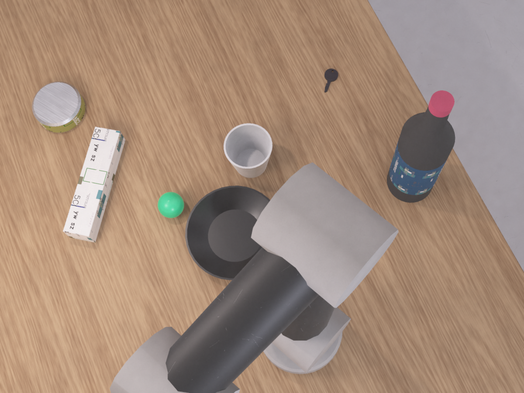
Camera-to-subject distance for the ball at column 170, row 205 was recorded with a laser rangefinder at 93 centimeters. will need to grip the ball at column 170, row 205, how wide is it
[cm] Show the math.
Depth ≈ 93.0 cm (from the question)
Opposite edges: (161, 214), (180, 195)
Size in the image = √((180 − 161)² + (214 − 195)²) = 27 px
Focal length ≈ 750 px
Actual size = depth × size in the image ÷ focal length = 93.0 × 27 ÷ 750 = 3.3 cm
